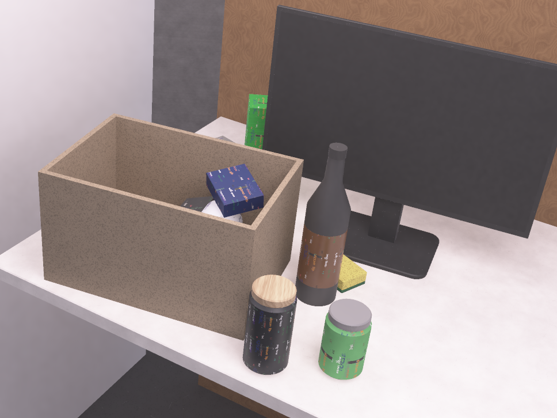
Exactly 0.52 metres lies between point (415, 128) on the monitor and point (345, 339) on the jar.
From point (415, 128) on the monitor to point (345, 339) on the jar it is 0.52 metres.
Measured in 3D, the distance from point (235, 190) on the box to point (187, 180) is 0.2 metres.
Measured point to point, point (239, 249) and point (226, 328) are 0.19 metres apart.
